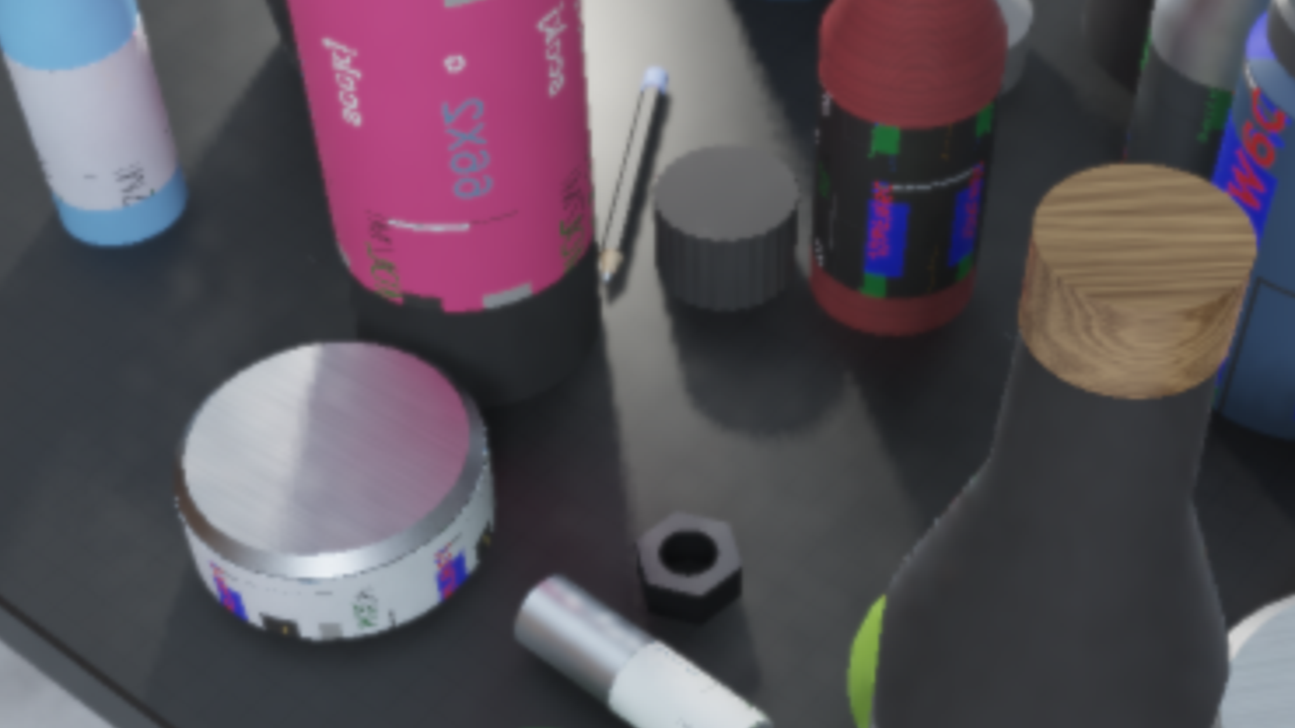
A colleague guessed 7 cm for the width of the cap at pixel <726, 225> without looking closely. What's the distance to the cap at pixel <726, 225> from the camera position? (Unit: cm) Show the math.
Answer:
True size ≈ 4.2 cm
Edge pixels: (656, 227), (796, 227)
Size in pixels = 796 - 656 = 140 px
Focal length ≈ 1920 px
Distance from the camera = focal length * true size / size in pixels = 1920 * 4.2 / 140 = 57.6 cm
